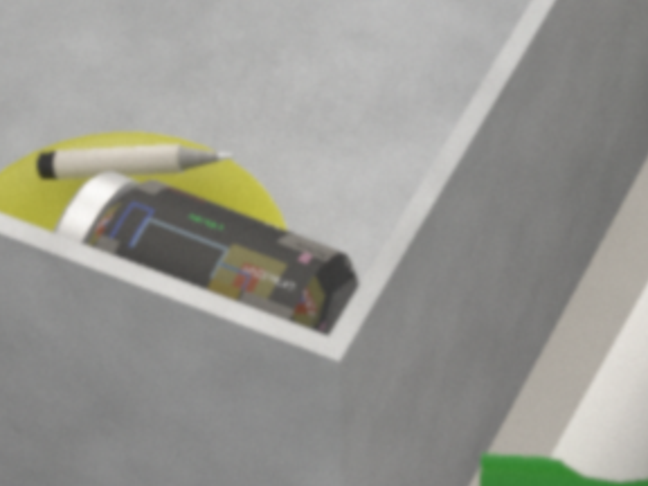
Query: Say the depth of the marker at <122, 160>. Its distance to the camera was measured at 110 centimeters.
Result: It's 110 centimeters.
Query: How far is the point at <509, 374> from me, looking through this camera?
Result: 104.5 centimeters.
